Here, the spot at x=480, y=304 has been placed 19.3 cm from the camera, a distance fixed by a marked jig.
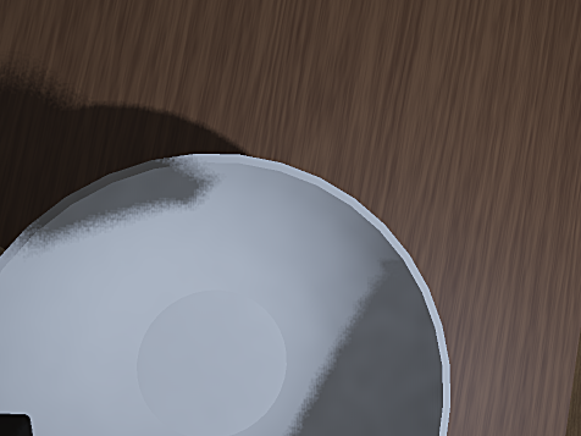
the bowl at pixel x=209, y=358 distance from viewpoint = 16.9 cm
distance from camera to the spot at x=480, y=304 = 19.3 cm
